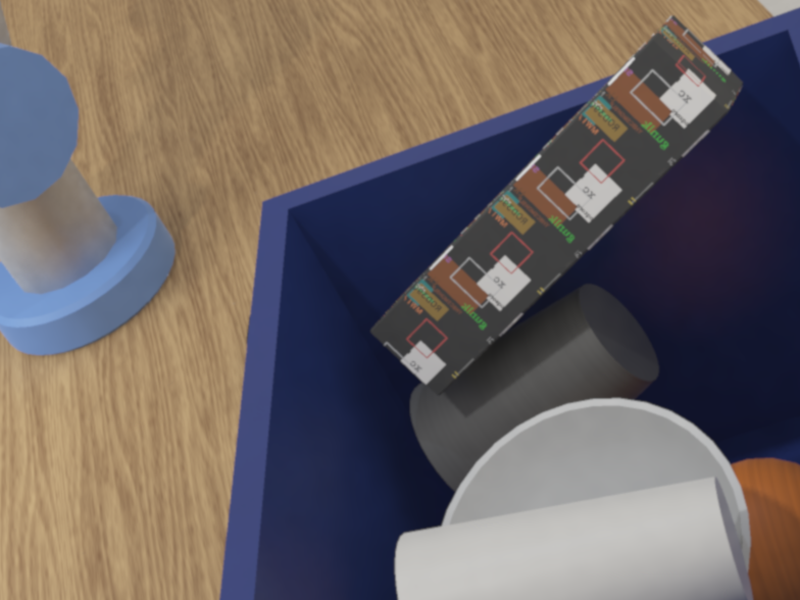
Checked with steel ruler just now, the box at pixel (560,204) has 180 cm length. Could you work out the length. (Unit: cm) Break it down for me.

180 cm can't be right, so I'll go by the picture.
Distance from the camera ≈ 71.2 cm
Edge pixels: (407, 366), (710, 52)
Size in the image = √((710 - 407)² + (366 - 52)²) = 436 px
Focal length ≈ 1700 px
Physical size = distance from the camera × size in the image / focal length = 71.2 × 436 / 1700 = 18.3 cm
